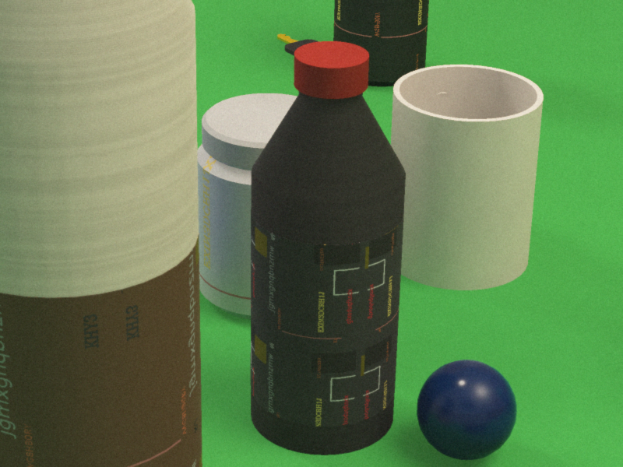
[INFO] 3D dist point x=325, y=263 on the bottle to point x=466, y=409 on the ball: 9 centimeters
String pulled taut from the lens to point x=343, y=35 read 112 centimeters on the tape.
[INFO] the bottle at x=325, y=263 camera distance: 68 centimeters
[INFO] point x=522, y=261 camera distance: 88 centimeters
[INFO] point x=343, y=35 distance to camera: 112 centimeters
